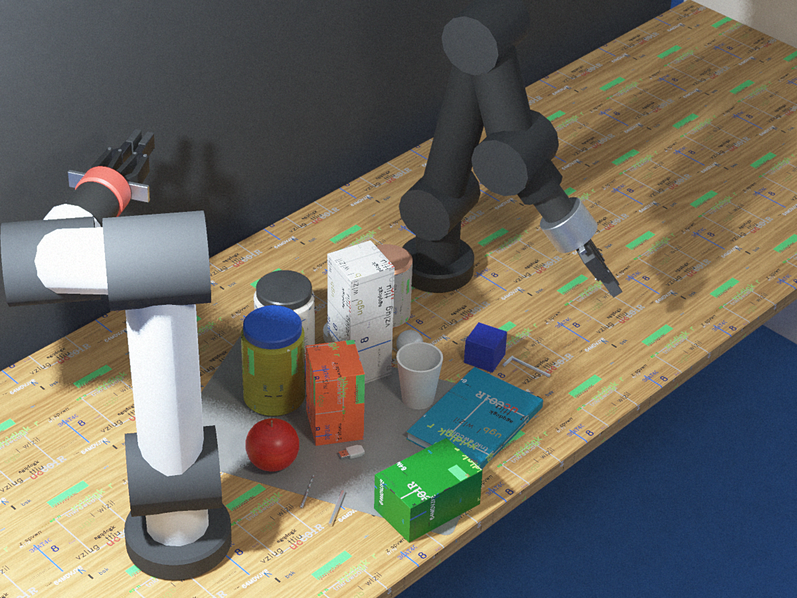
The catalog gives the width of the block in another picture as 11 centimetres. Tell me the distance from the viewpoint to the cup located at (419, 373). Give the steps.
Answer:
Actual size ≈ 5.6 cm
Edges: (399, 375), (439, 375)
Size in the image = 439 − 399 = 40 px
Focal length ≈ 1730 px
Depth = focal length × actual size / size in the image = 1730 × 5.6 / 40 = 242.2 cm
